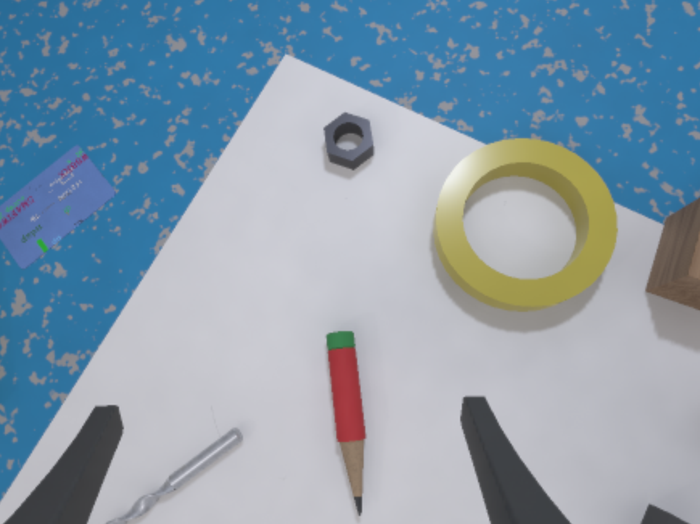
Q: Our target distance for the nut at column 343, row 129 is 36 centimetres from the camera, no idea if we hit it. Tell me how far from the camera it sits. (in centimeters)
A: 37.8
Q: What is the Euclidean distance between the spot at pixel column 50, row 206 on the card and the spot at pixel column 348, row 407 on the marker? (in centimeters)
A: 26.2
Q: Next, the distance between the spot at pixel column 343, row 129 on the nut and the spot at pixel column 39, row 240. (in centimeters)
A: 23.4
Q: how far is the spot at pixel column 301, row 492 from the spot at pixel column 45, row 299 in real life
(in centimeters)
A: 22.1
